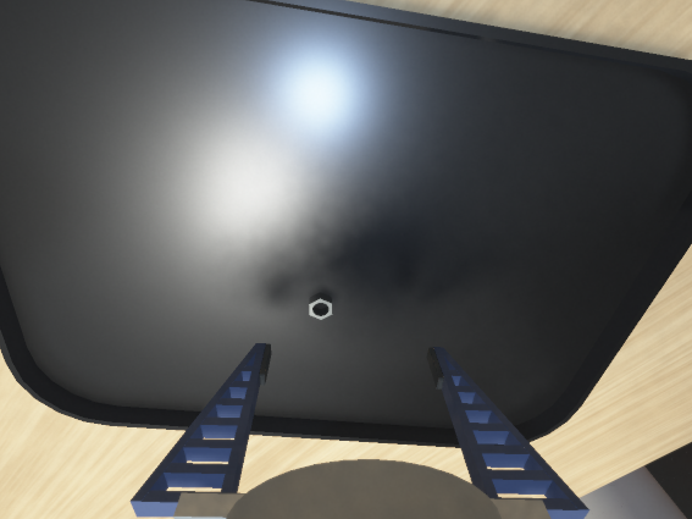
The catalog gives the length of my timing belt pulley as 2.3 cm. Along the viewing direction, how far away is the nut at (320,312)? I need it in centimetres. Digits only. 15.7
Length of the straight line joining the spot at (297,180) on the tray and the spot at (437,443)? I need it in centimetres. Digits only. 15.7
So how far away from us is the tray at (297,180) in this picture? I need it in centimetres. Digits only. 13.1
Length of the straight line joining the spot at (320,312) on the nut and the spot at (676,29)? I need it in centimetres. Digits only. 15.5
